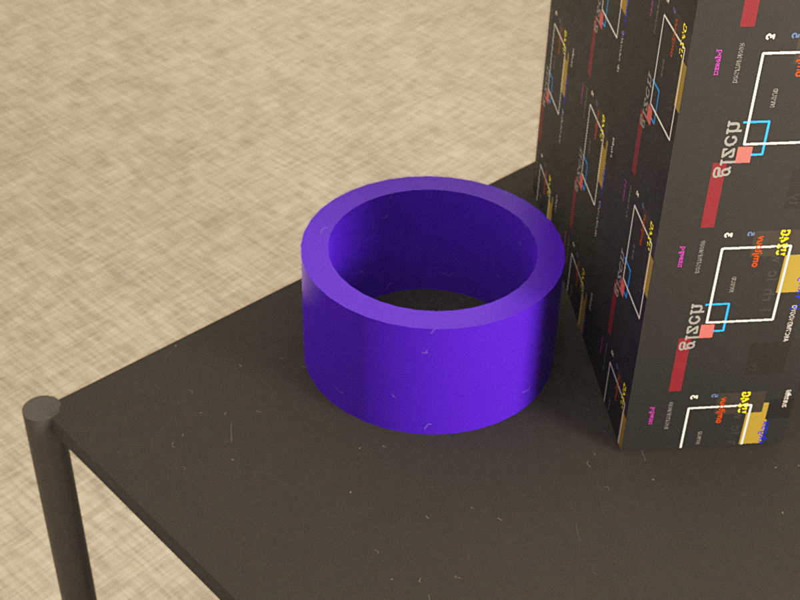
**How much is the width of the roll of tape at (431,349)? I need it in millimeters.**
91 millimeters

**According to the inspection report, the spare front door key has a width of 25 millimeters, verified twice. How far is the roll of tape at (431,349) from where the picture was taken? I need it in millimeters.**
439 millimeters

